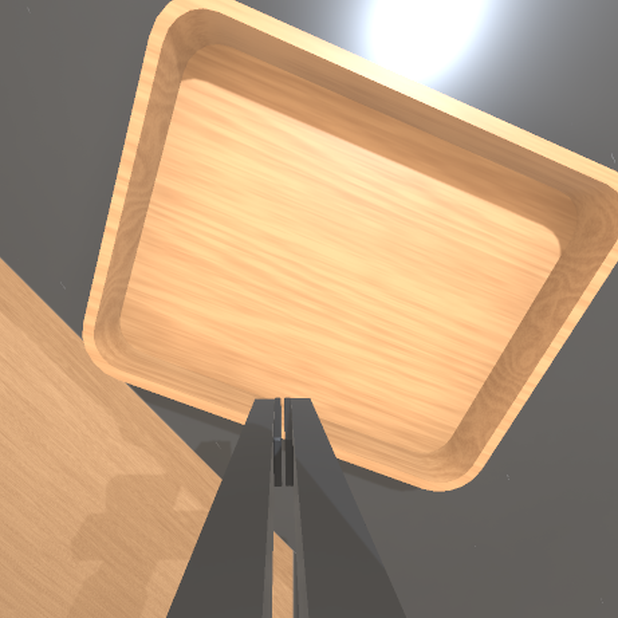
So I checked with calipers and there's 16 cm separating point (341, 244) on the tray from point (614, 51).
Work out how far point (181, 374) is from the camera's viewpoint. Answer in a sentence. It's 20.5 cm away.
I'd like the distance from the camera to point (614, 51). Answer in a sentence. The camera is 19.1 cm from point (614, 51).
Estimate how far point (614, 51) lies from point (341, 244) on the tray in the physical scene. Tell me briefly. 16 cm, going by the figure you gave.
